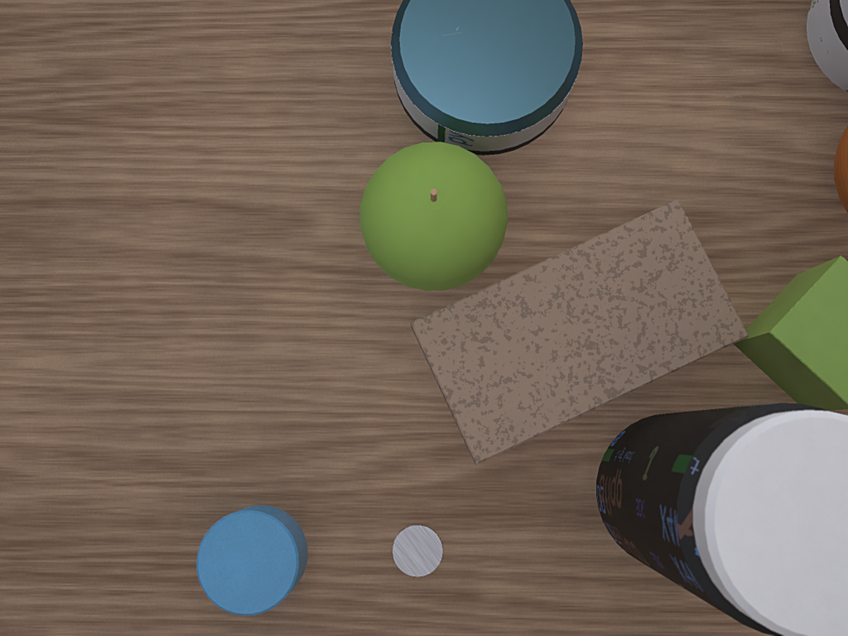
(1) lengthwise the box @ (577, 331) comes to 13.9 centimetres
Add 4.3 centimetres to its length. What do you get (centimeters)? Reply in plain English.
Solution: That would be 18.2 centimetres.
